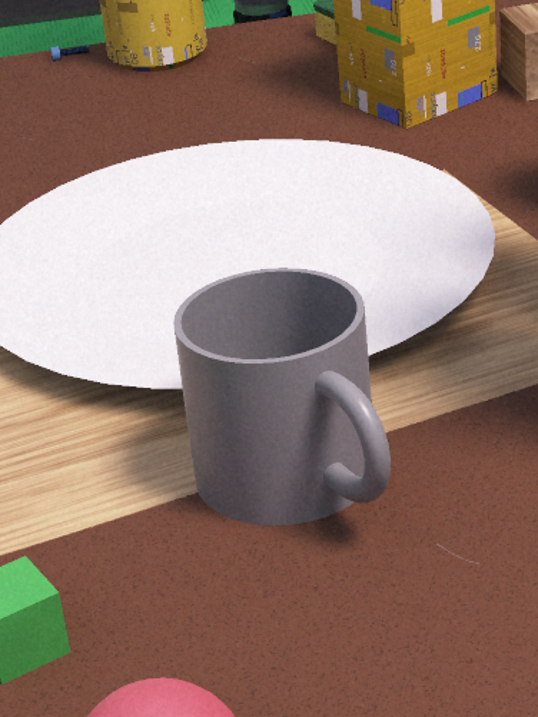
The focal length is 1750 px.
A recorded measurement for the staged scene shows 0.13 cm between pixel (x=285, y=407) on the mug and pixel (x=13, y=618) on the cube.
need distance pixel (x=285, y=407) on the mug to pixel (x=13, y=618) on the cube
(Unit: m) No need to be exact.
I think there's been a mix-up: it looks like 0.13 m, not 0.13 cm.

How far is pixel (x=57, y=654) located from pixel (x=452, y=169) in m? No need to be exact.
approx. 0.43 m

